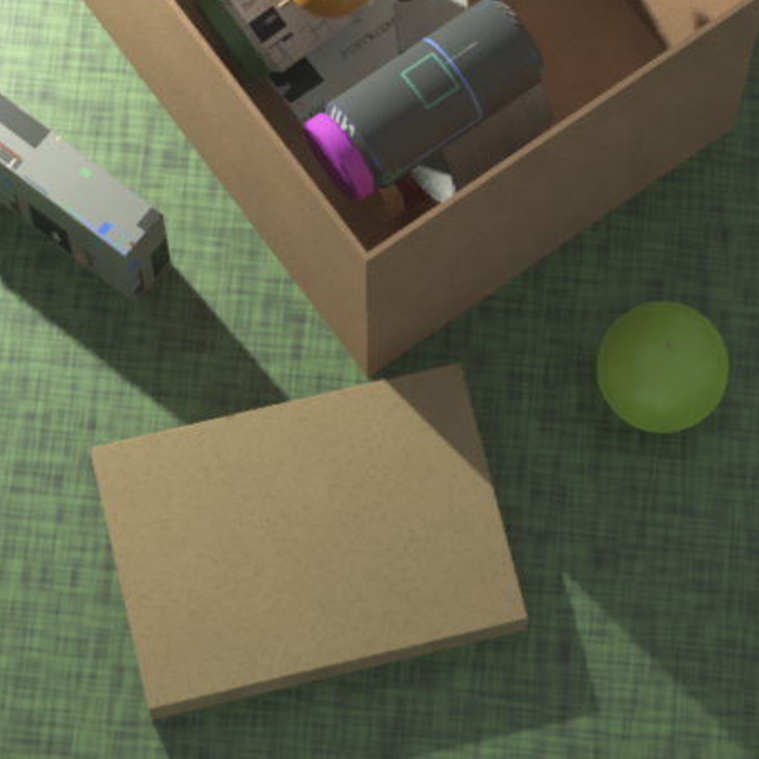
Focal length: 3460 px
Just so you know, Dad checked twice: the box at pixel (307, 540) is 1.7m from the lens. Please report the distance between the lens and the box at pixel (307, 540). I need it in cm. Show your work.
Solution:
Distance from the camera ≈ 170.0 cm (from the question)
There's nothing to calculate: the depth is 170.0 cm.
